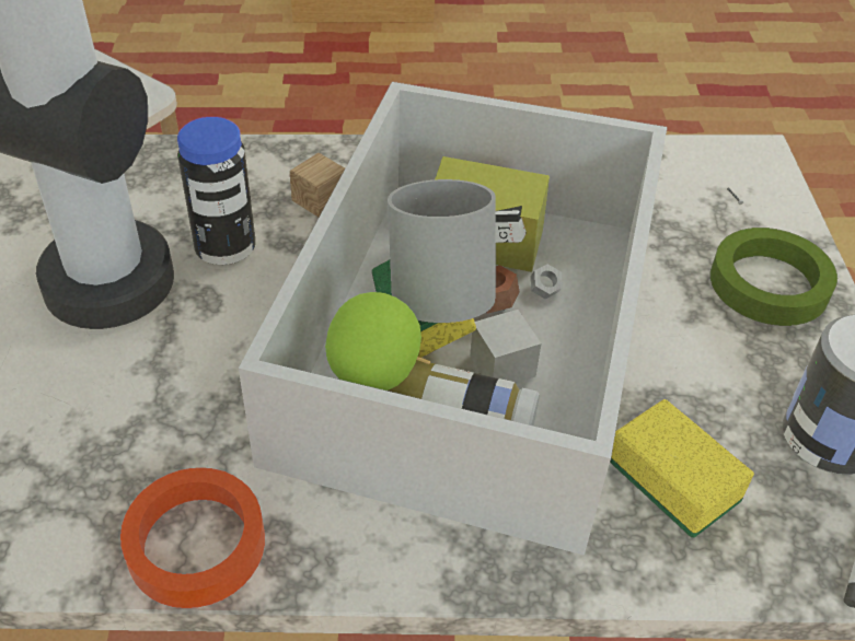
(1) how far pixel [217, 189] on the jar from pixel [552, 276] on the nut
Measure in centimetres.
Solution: From pixel [217, 189] on the jar to pixel [552, 276] on the nut it is 31.4 cm.
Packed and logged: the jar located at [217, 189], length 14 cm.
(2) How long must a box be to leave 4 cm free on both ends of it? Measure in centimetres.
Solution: That would be 22 cm.
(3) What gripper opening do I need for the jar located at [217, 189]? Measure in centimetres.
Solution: For the jar located at [217, 189], the width is 5.7 cm.
